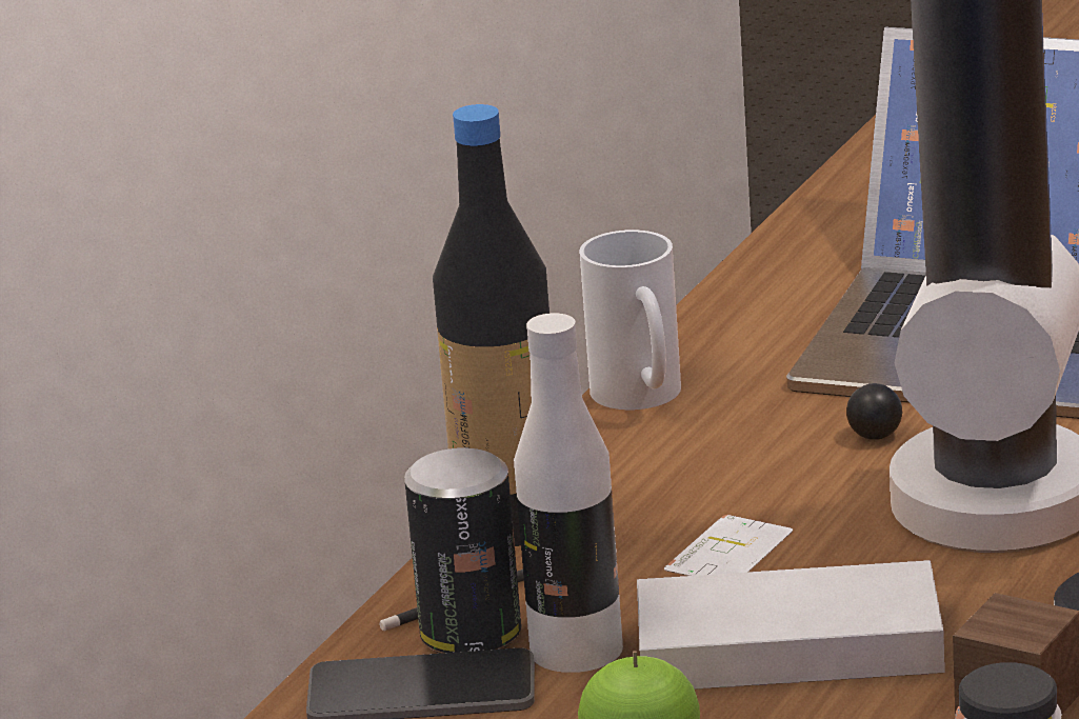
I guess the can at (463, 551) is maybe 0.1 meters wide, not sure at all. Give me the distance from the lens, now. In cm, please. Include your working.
Real size ≈ 6.5 cm
Opposite edges: (412, 554), (514, 545)
Apparent size = √((514 − 412)² + (554 − 545)²) = 102 px
Focal length ≈ 3830 px
Depth = focal length × real size / apparent size = 3830 × 6.5 / 102 = 244.1 cm
